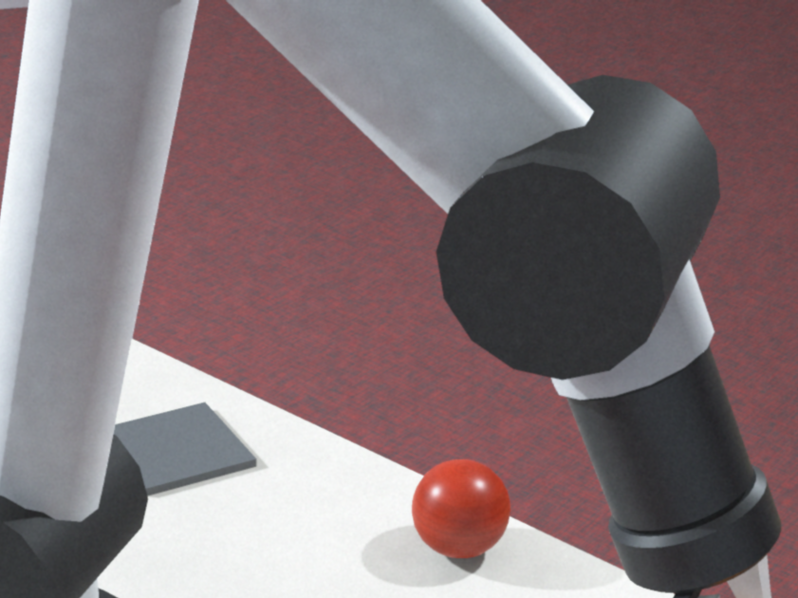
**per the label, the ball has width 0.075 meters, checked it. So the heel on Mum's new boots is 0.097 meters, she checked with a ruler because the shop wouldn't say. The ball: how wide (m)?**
0.075

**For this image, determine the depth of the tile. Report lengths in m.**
1.48

